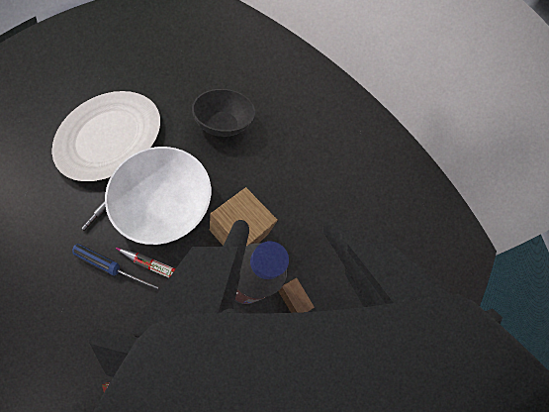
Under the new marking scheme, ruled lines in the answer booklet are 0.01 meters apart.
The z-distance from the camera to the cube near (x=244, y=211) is 0.304 meters.
